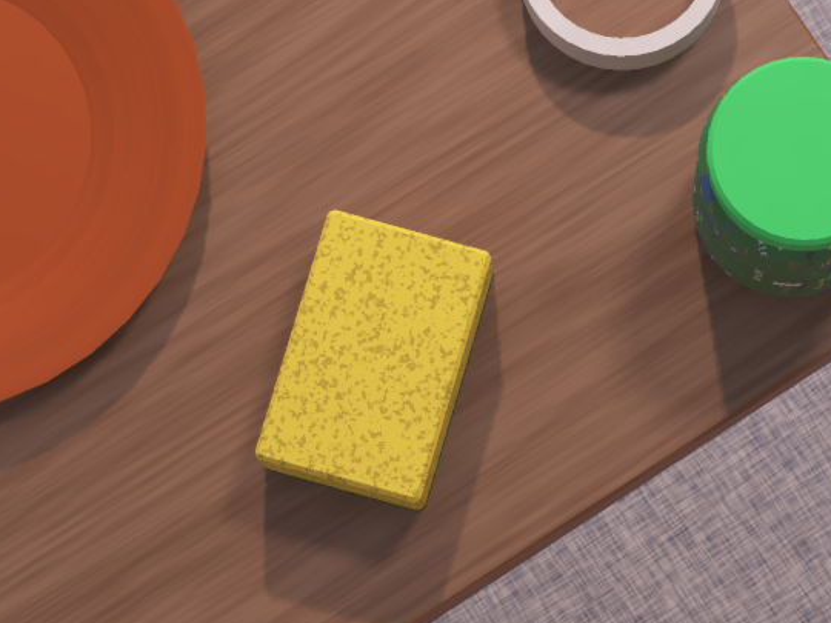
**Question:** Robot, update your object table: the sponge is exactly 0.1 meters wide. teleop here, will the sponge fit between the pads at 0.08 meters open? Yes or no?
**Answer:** No

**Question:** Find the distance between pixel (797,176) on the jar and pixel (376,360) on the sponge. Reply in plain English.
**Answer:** The direct distance between pixel (797,176) on the jar and pixel (376,360) on the sponge works out to 0.26 meters.

